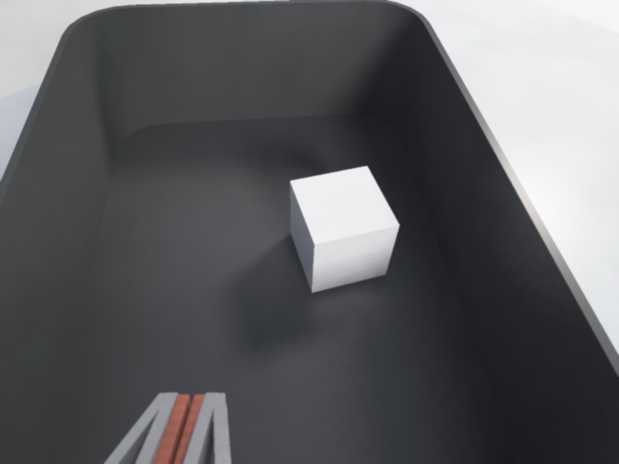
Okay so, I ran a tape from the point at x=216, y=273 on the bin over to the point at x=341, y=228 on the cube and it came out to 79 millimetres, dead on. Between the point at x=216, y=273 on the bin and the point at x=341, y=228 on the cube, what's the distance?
79 millimetres.
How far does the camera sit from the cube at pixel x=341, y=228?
Approximately 222 millimetres.
